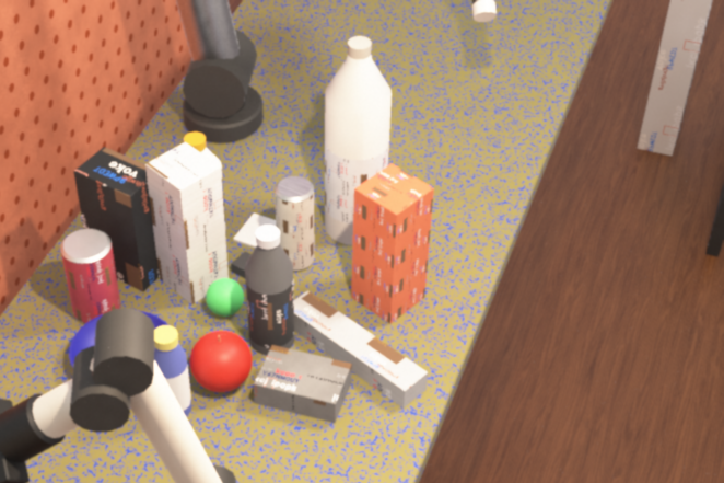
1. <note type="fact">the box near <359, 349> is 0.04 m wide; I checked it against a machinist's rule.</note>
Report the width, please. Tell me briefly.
The span of the box near <359, 349> from edge to edge is 0.04 m.
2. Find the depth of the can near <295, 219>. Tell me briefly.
The camera is separated from the can near <295, 219> by 1.37 m.
